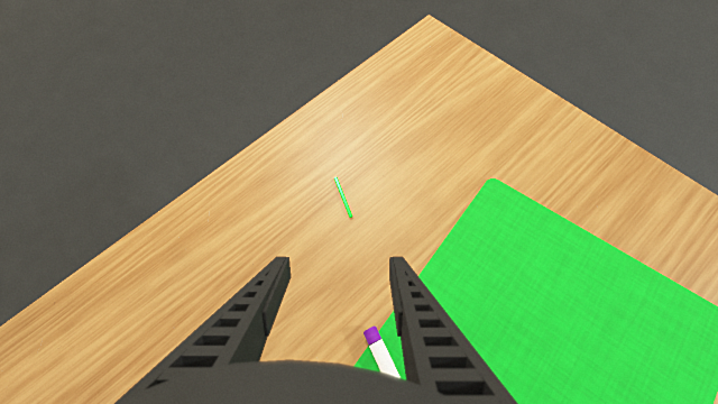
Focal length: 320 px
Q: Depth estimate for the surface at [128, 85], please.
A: 139.4 cm
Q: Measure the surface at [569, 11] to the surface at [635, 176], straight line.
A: 148.5 cm
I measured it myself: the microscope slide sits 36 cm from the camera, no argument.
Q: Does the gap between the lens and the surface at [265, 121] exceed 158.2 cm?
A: nope
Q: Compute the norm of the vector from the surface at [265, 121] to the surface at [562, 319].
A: 121.1 cm
